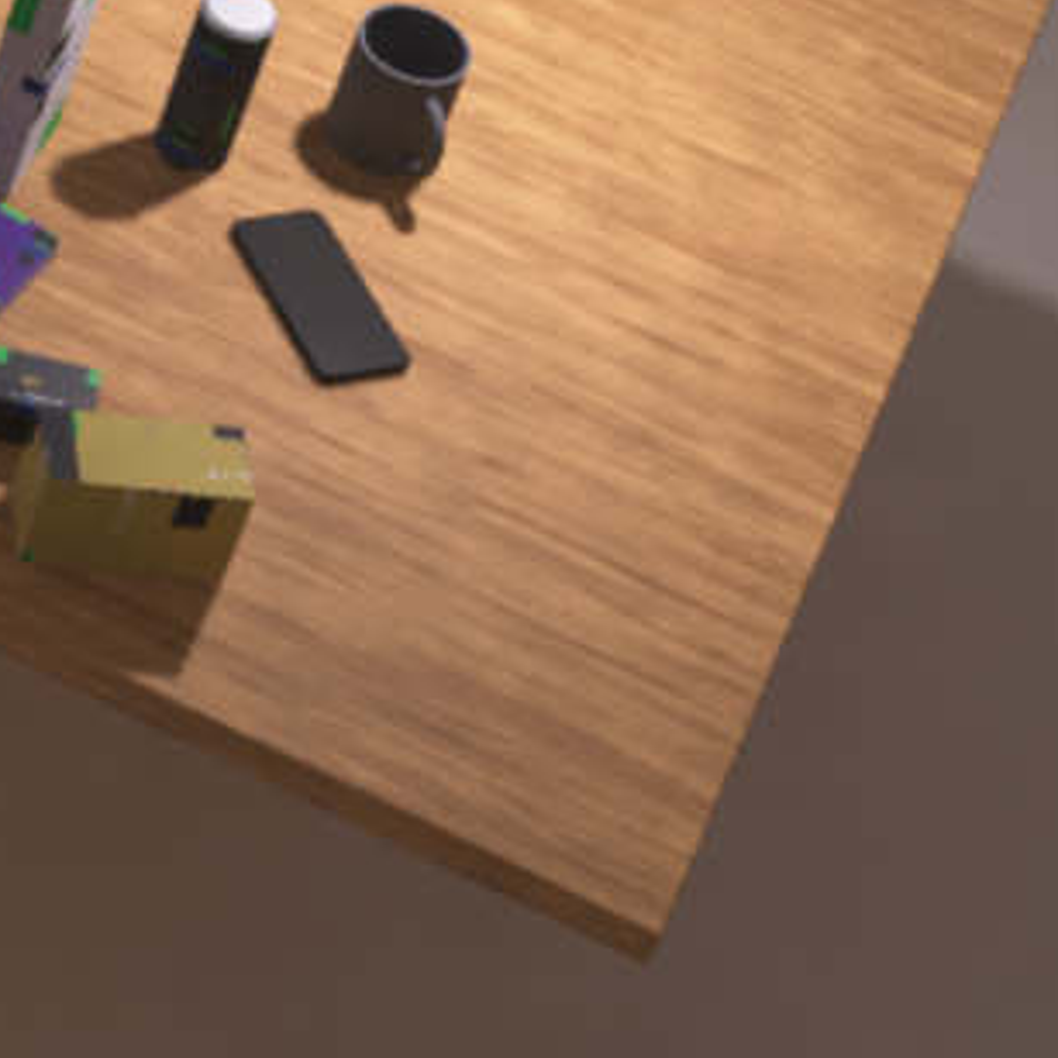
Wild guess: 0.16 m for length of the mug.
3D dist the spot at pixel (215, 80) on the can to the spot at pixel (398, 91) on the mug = 0.14 m
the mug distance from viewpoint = 3.35 m
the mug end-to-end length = 0.12 m
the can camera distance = 3.29 m
